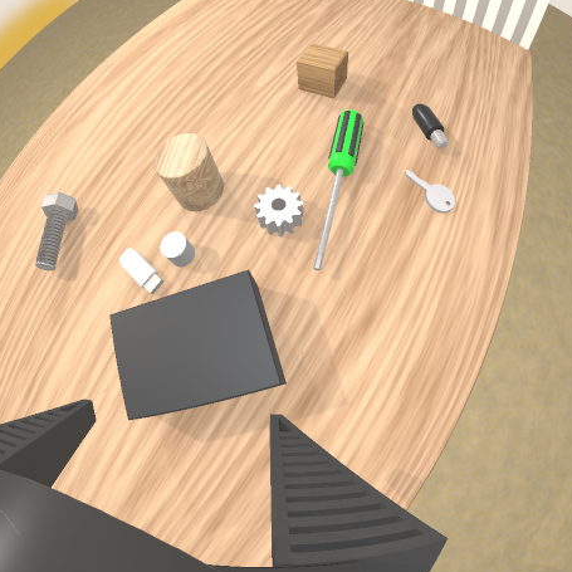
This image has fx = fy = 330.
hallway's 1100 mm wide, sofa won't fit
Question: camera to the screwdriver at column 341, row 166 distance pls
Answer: ~221 mm

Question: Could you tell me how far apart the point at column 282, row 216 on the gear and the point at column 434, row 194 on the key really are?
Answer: ~119 mm

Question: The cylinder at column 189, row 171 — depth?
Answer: ~194 mm

